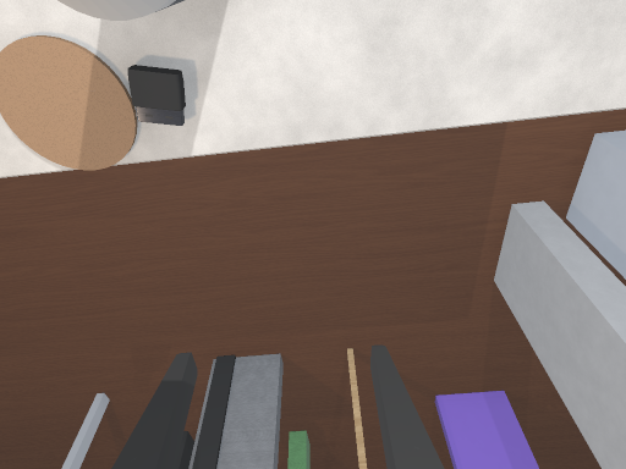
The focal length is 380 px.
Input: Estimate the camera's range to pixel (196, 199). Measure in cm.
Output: Around 140.4 cm.
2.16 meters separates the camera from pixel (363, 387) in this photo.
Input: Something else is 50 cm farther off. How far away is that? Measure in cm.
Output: That would be 266 cm.
